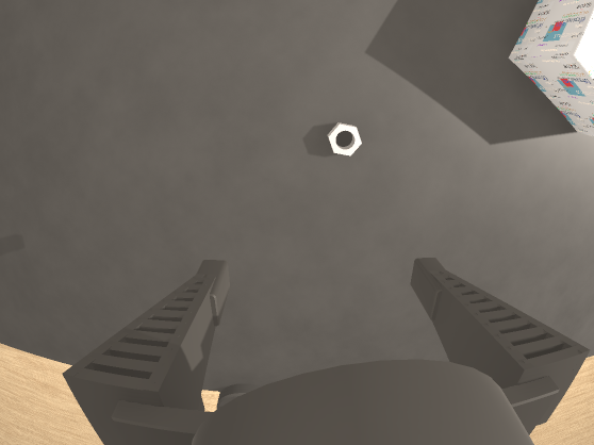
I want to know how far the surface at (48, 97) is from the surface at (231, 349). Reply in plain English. ~36.2 cm
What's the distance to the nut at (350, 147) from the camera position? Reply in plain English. Somewhere near 28.8 cm.
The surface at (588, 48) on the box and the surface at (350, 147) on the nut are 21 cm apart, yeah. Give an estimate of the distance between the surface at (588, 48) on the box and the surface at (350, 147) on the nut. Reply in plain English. I get 21 cm.
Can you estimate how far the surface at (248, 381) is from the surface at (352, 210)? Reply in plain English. 25.5 cm
